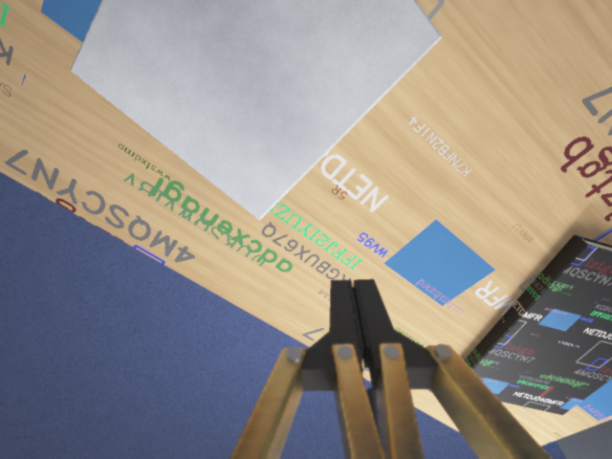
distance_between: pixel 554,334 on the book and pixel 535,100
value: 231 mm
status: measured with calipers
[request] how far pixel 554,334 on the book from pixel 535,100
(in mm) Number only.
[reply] 231
